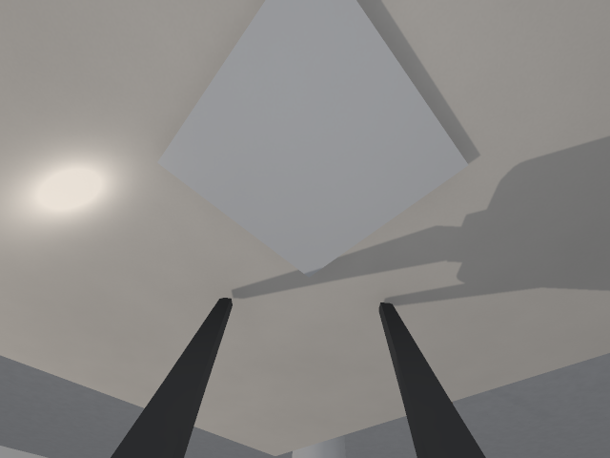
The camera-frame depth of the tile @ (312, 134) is 7.6 centimetres.
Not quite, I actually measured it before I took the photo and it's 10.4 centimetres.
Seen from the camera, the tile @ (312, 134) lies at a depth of 10.4 centimetres.
